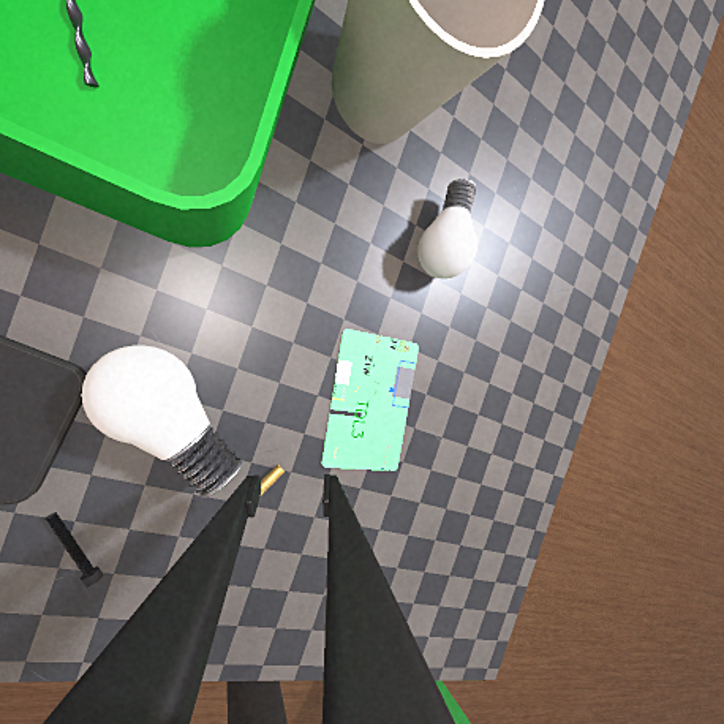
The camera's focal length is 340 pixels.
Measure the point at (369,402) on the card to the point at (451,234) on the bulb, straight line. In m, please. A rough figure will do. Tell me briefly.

approx 0.11 m

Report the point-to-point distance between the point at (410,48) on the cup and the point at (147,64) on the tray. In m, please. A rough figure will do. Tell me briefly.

Around 0.12 m.

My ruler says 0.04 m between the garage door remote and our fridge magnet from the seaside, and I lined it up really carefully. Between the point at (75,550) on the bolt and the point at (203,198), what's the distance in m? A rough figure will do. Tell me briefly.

Roughly 0.17 m.

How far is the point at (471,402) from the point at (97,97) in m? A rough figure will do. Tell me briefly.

The distance is about 0.26 m.

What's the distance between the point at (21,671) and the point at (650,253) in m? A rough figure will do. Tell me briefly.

It's about 2.24 m.

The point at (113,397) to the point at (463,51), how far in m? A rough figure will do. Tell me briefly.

The distance is about 0.18 m.

